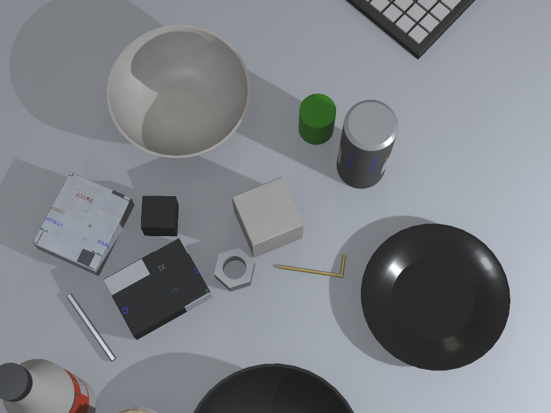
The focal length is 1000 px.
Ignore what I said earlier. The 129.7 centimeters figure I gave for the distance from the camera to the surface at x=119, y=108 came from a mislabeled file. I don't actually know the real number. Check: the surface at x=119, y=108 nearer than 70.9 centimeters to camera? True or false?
false
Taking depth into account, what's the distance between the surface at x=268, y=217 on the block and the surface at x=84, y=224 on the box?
about 19.5 centimeters
